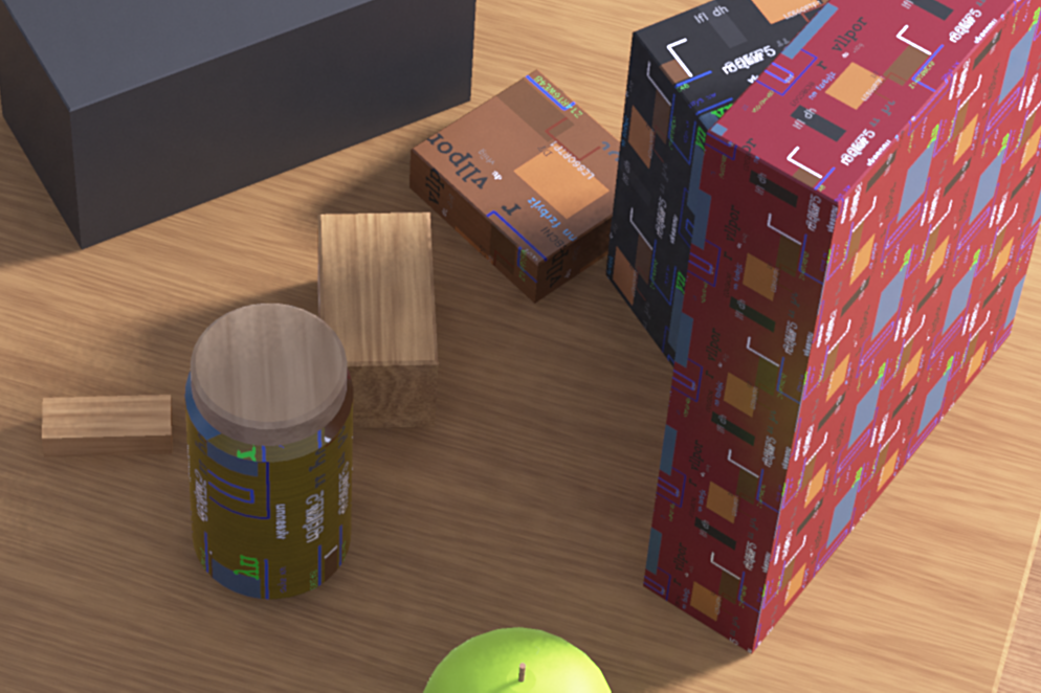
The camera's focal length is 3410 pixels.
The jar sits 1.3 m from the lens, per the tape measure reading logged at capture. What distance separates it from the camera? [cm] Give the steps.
Distance: about 130.0 cm (given)
So the depth is 130.0 cm.
